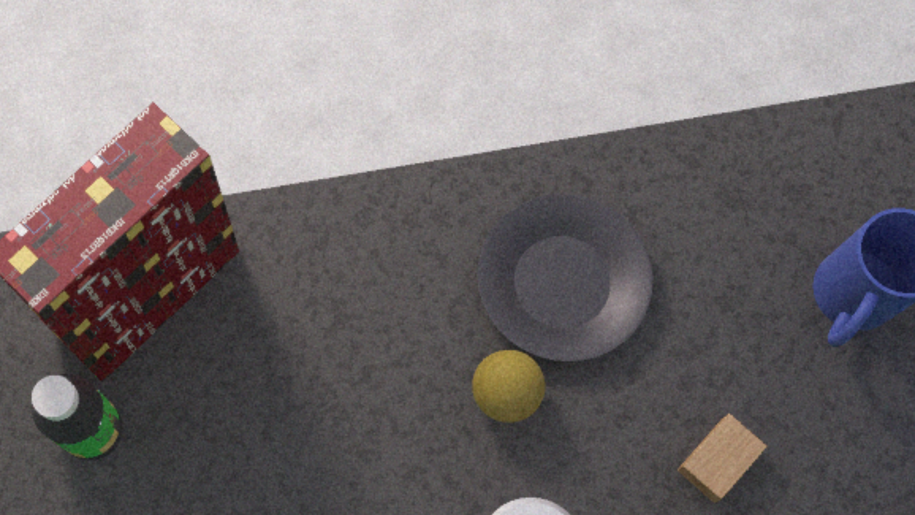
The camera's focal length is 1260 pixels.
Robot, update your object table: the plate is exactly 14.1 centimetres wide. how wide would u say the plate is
14.1 centimetres, going by the figure you gave.
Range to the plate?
The depth is 104.2 centimetres.
